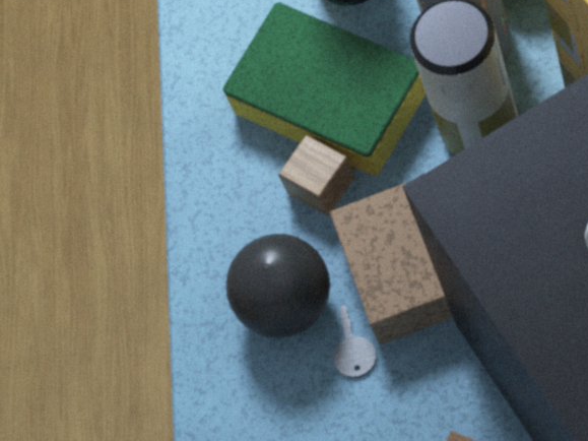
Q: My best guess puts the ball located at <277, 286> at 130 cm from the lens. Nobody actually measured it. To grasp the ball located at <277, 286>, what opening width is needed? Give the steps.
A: Depth ≈ 156.3 cm
Edges: (241, 322), (314, 249)
Size in the image = √((314 − 241)² + (322 − 249)²) = 103 px
Focal length ≈ 2470 px
Real size = depth × size in the image / focal length = 156.3 × 103 / 2470 = 6.5 cm
